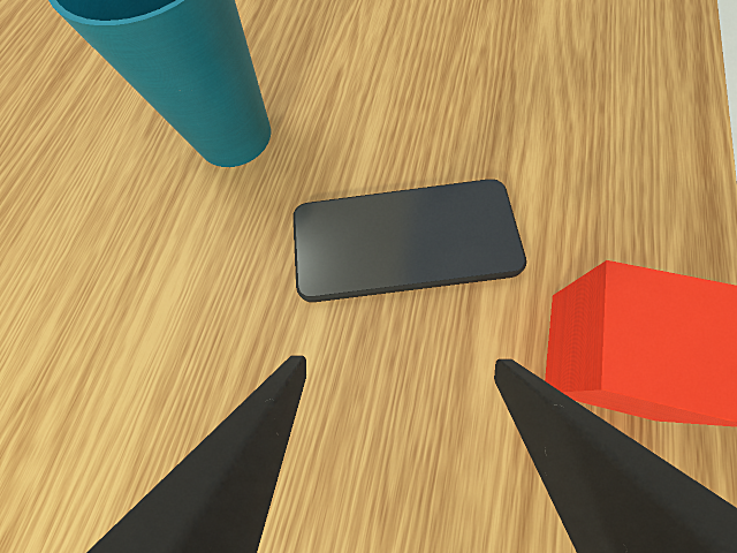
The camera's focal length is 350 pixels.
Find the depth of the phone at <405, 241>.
Close to 22 centimeters.
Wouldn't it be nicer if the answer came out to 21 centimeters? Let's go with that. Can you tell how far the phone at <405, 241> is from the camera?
Maybe 22 centimeters.
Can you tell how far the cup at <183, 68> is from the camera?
Around 17.4 centimeters.
